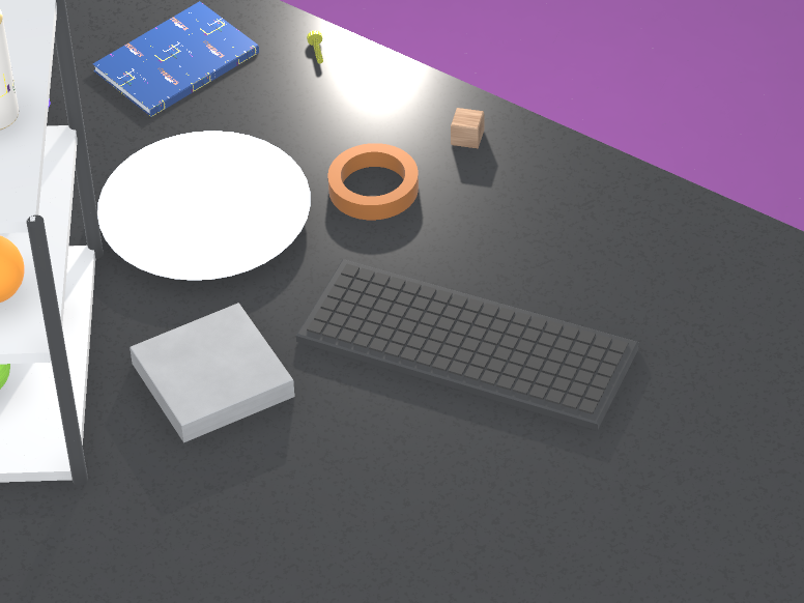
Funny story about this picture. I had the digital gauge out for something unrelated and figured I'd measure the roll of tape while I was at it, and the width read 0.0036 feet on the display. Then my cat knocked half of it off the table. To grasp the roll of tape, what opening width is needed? I think there's been a mix-up: it looks like 0.3 feet, not 0.0036 feet.
